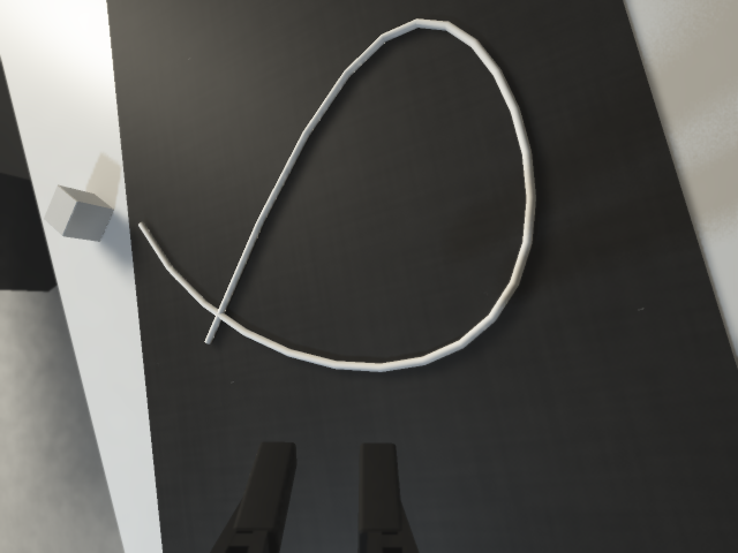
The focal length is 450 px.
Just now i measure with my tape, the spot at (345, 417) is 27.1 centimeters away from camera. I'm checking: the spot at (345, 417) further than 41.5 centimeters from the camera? Nope.
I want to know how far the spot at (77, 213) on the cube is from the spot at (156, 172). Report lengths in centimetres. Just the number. 6.9
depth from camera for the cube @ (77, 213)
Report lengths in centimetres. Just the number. 35.2
